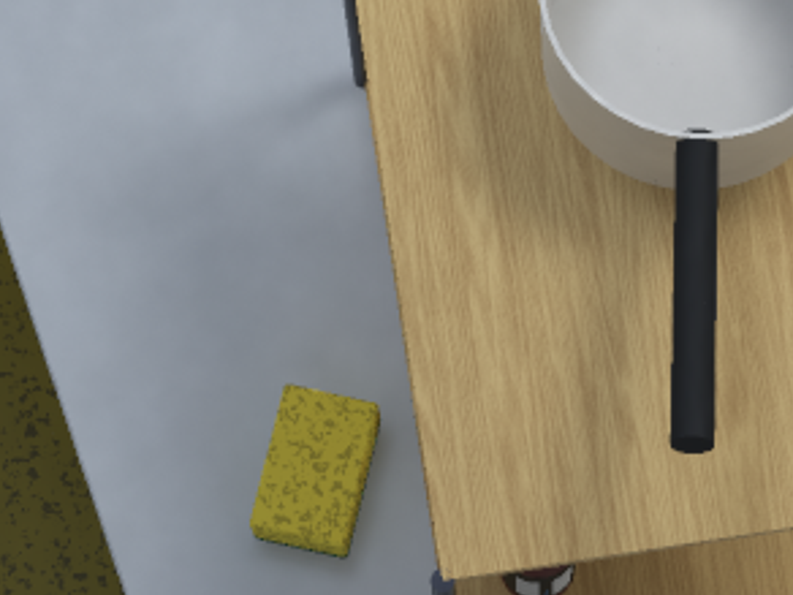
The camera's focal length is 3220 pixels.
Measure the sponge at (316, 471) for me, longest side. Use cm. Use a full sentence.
The overall length of the sponge at (316, 471) works out to 10 centimetres.
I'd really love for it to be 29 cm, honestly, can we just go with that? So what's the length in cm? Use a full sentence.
Along its longest axis, the sponge at (316, 471) measures 10 centimetres.
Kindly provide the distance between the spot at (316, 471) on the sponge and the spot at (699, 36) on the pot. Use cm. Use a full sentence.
In the real scene, the spot at (316, 471) on the sponge and the spot at (699, 36) on the pot are separated by 38 centimetres, point to point.
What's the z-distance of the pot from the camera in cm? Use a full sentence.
The pot is at a depth of 176 centimetres.
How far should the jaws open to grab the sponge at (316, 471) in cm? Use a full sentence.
The physical width of the sponge at (316, 471) comes out to 6 centimetres.
